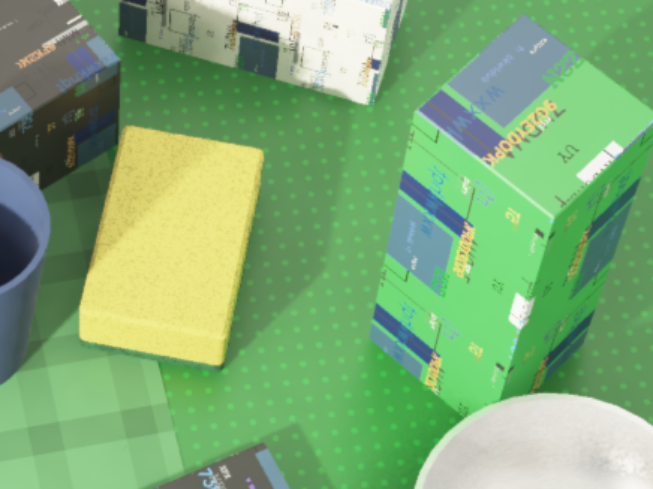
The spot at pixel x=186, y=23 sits 50.1 inches from the camera.
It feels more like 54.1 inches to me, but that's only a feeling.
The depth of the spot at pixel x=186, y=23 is 50.1 inches.
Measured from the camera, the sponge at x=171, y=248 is 47.2 inches away.
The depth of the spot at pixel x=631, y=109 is 42 inches.
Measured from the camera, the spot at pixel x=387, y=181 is 50 inches away.
